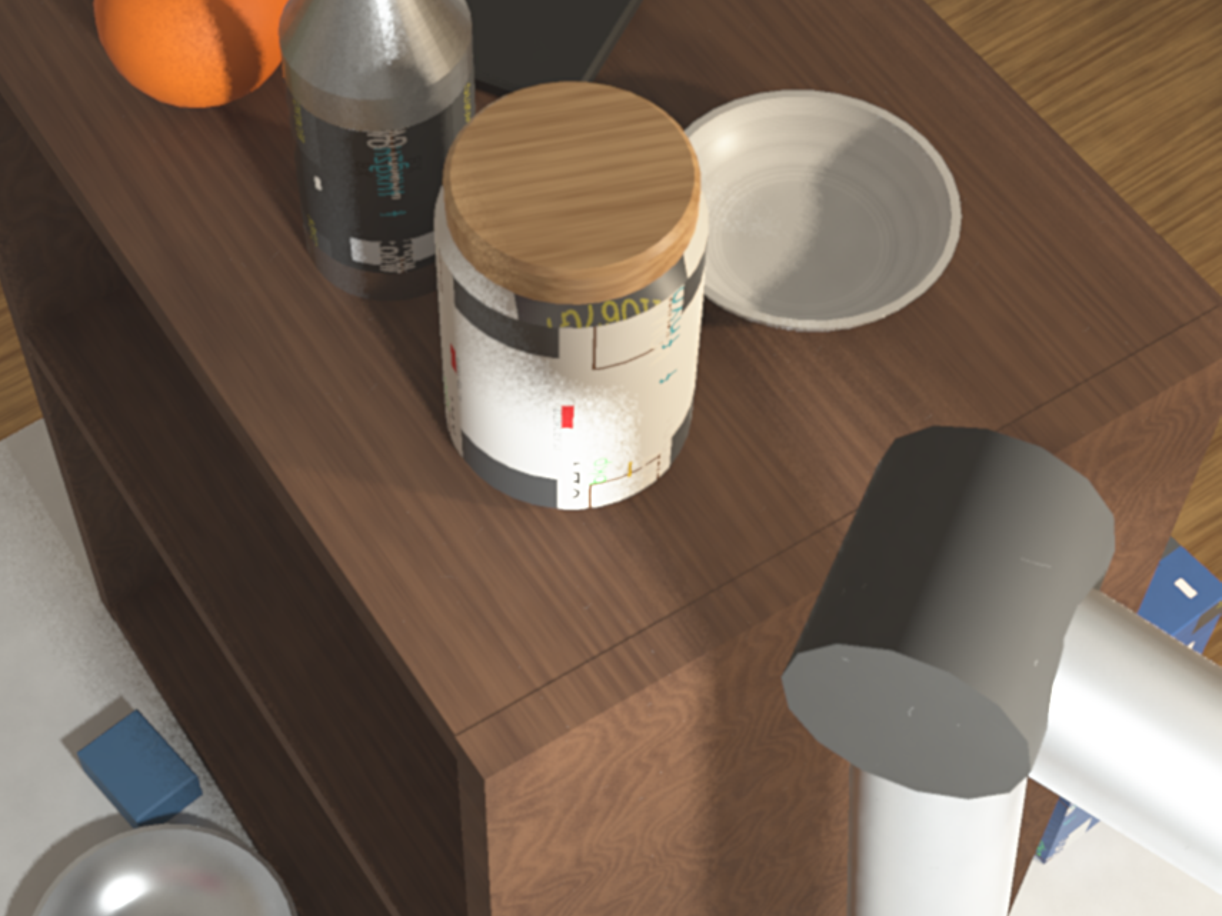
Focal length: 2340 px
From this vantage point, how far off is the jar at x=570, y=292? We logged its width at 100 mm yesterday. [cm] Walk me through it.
Actual span = 10.0 cm, as given
Edges: (439, 295), (702, 295)
Apparent span = 702 - 439 = 263 px
Distance = focal length * actual span / apparent span = 2340 * 10.0 / 263 = 89.0 cm
